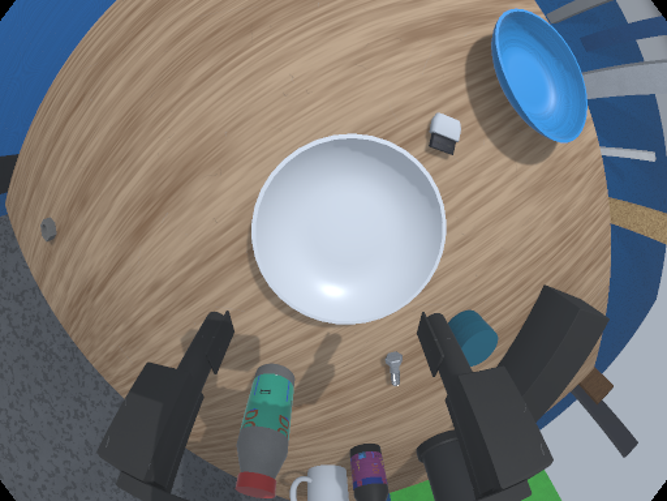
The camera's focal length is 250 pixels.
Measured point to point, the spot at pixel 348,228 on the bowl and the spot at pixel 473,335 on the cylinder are 14.7 cm apart.
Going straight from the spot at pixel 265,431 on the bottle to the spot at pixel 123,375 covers 27.7 cm.
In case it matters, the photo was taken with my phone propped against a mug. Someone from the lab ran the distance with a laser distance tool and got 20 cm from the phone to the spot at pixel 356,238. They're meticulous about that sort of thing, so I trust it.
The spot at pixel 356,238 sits 20 cm from the camera.
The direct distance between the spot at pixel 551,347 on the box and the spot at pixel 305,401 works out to 29.6 cm.
